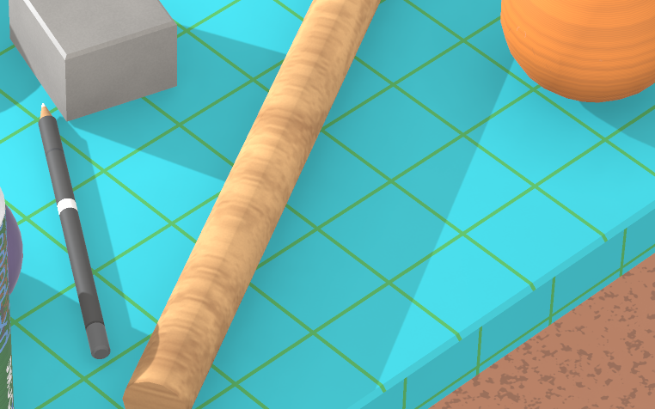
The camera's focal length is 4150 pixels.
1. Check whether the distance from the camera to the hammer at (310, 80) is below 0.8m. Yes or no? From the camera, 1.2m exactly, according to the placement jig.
No
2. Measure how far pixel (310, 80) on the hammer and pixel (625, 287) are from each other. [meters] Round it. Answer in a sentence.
I get 0.6m.
